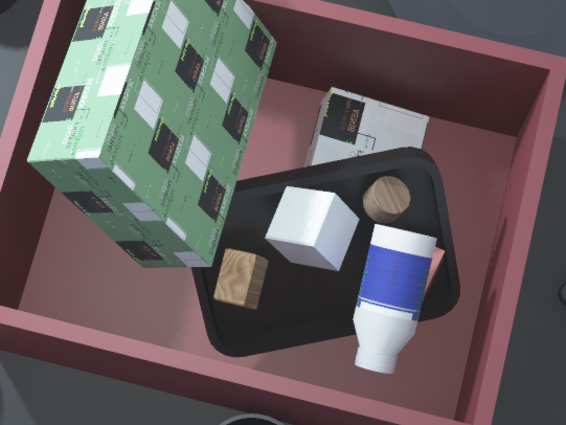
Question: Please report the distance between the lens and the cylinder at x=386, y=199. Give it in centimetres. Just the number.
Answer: 110.2

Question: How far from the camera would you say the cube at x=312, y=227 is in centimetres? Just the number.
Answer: 106.8

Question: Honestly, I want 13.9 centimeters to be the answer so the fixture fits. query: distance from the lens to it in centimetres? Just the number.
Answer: 106.8

